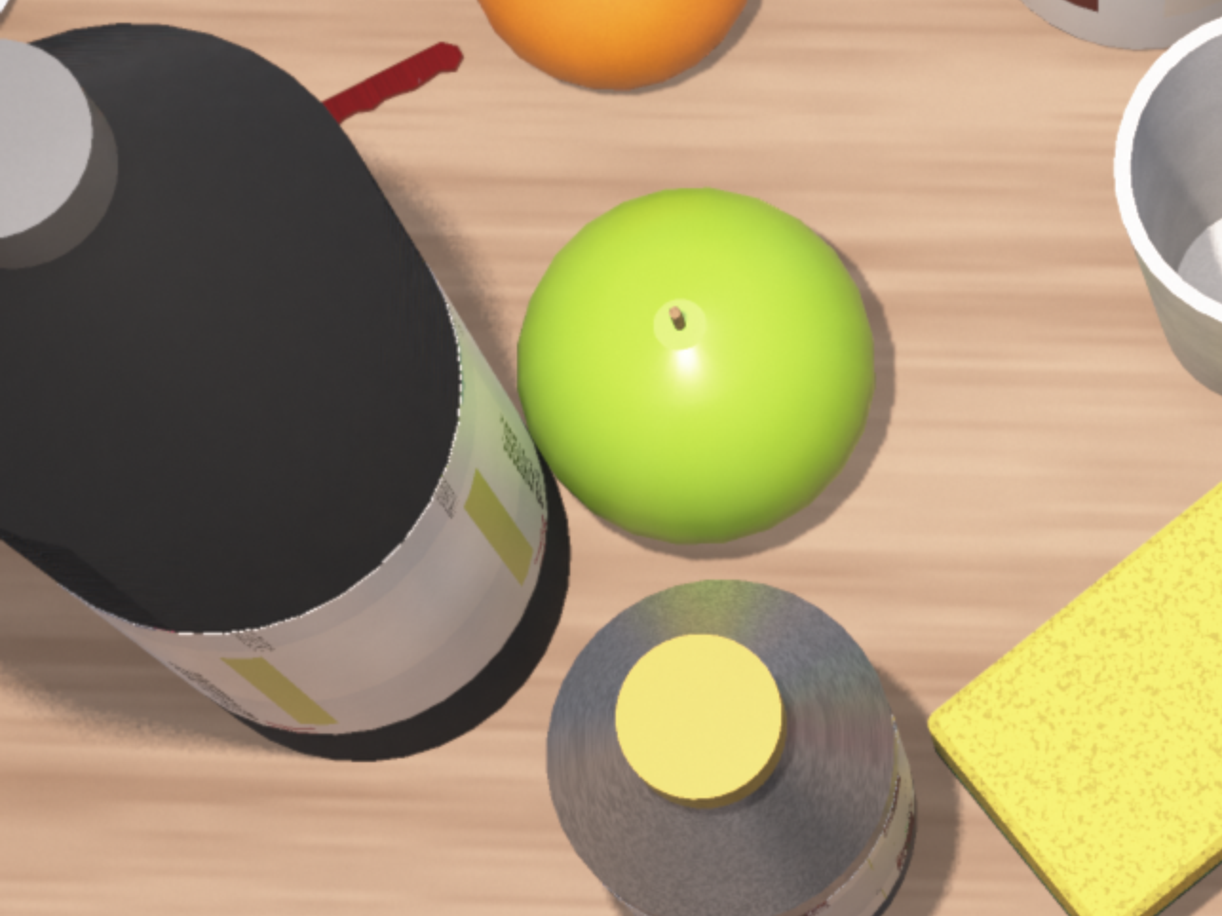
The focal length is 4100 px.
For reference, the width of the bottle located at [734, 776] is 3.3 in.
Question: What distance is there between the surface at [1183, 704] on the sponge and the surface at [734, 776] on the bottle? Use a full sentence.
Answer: In the real scene, the surface at [1183, 704] on the sponge and the surface at [734, 776] on the bottle are separated by 6.9 in, point to point.

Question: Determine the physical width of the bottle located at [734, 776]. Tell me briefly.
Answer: In reality, the bottle located at [734, 776] is 3.3 in wide.

